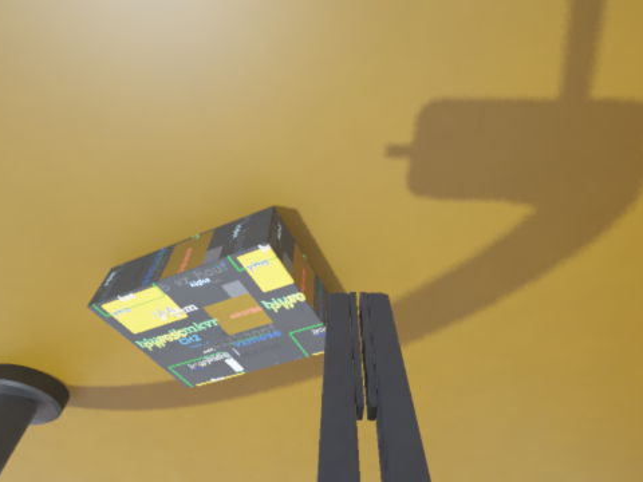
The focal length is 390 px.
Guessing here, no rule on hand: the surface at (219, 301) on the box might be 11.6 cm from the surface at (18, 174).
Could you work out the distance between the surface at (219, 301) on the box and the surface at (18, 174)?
Around 15.3 cm.
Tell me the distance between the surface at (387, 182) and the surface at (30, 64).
~21.3 cm
